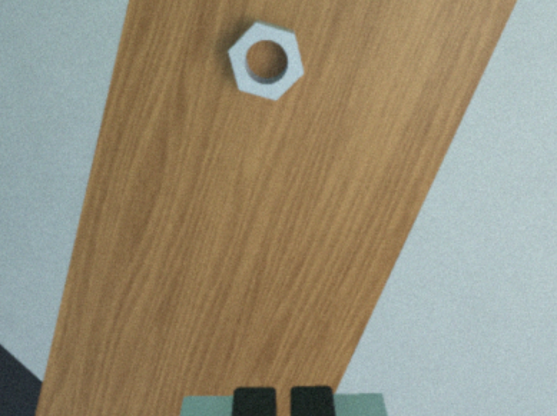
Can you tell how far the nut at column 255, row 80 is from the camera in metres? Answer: 0.371
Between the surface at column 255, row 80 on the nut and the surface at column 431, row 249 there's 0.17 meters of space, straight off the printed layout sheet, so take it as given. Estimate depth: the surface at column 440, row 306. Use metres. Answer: 0.456
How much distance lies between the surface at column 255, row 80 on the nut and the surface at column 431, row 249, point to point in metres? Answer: 0.17
